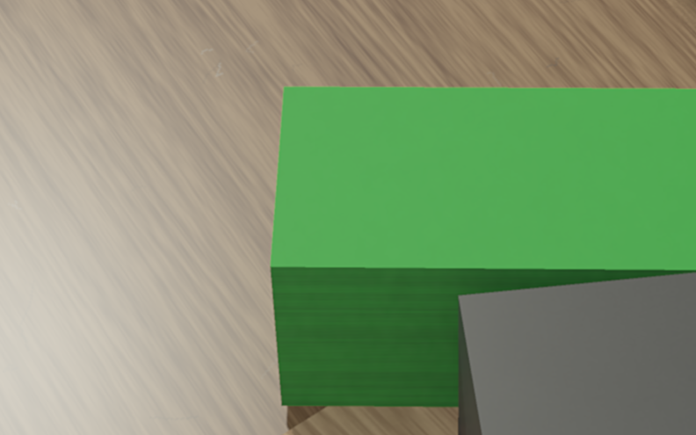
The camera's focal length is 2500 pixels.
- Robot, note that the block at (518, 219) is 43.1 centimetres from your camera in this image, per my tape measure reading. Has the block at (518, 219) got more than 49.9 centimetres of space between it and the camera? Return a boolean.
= False
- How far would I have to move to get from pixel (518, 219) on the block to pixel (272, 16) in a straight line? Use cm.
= 11.4
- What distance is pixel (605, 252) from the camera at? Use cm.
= 42.5
